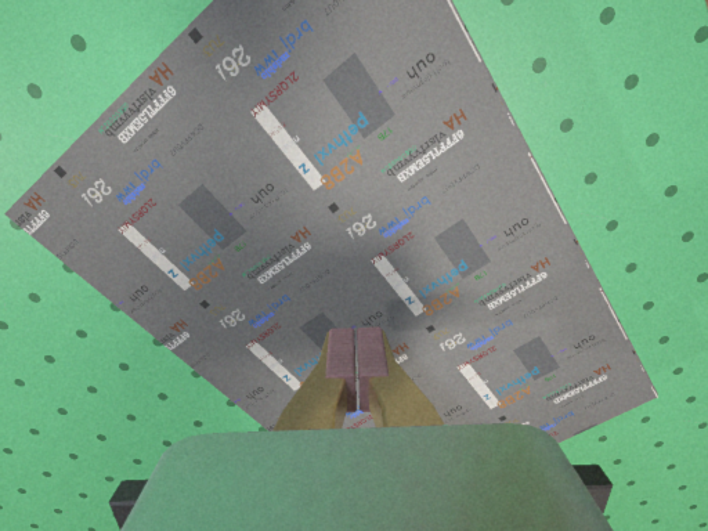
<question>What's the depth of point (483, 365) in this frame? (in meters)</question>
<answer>0.166 m</answer>
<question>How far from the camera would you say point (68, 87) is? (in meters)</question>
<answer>0.146 m</answer>
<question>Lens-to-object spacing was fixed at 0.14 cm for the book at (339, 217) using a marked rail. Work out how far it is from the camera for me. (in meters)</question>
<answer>About 0.135 m, going by the photo. Is 0.14 cm a typo?</answer>
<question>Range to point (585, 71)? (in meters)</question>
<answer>0.148 m</answer>
